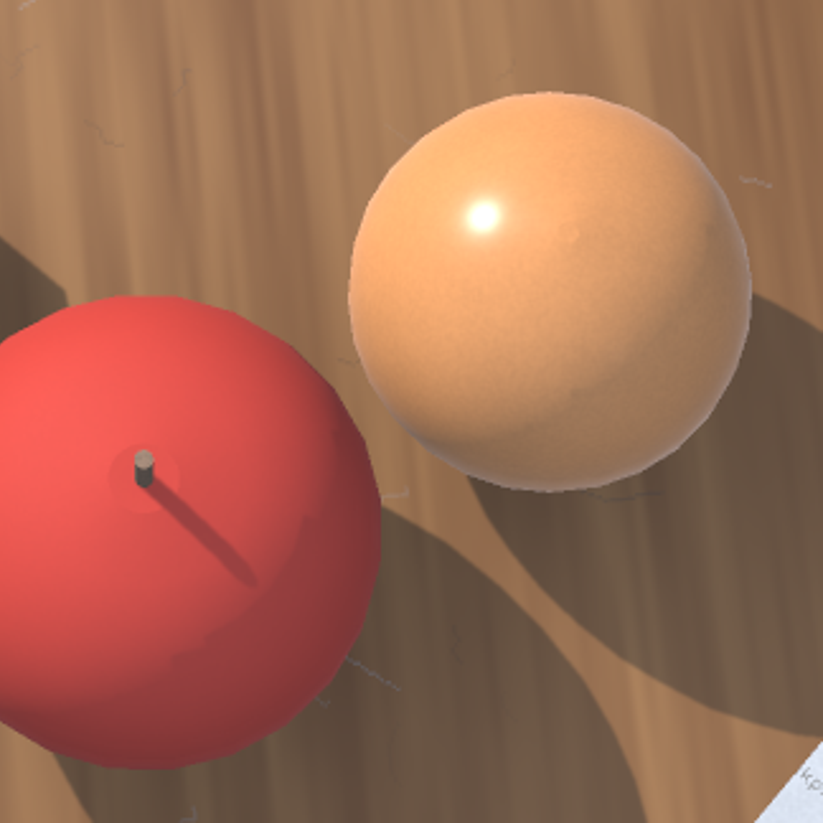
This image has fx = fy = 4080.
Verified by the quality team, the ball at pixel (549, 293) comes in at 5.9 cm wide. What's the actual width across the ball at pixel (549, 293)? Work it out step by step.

Physical size = 5.9 cm (your figure)
Answer: 5.9 cm
